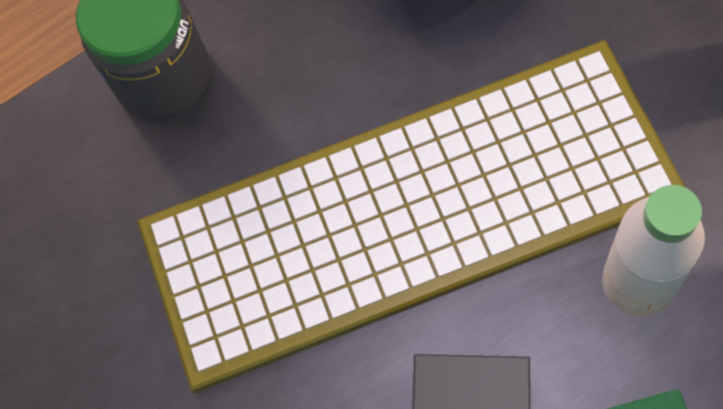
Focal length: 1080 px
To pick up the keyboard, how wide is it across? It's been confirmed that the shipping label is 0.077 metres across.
roughly 0.131 metres
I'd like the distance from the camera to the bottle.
roughly 0.616 metres
